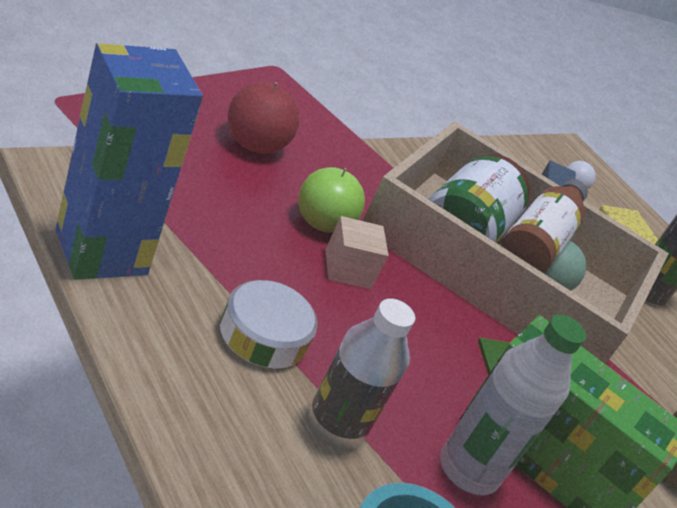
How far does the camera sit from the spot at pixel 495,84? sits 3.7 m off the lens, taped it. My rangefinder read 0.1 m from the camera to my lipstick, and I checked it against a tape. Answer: 3.7 m, as you mentioned.
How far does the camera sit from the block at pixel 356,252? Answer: 1.147 m from the camera.
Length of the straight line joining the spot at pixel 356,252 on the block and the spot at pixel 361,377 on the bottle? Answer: It comes to 0.268 m.
